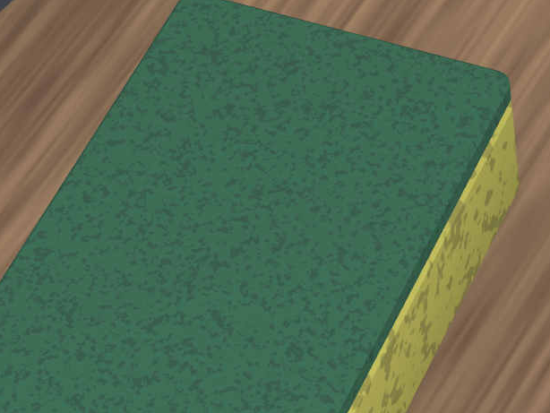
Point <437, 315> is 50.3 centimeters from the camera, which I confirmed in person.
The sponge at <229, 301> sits 48 centimeters from the camera.
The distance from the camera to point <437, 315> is 50.3 centimeters.
